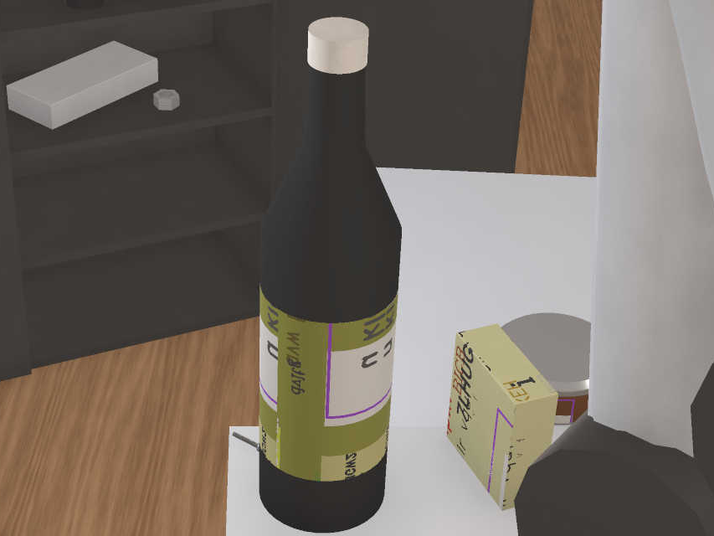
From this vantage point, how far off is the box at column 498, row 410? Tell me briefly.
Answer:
Around 866 millimeters.
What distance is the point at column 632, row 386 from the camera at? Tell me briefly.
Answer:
Looks like 604 millimeters.
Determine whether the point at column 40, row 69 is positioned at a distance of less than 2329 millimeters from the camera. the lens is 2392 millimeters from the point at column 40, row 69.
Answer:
No
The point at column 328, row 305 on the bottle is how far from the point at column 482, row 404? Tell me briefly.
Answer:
Straight line: 165 millimeters.
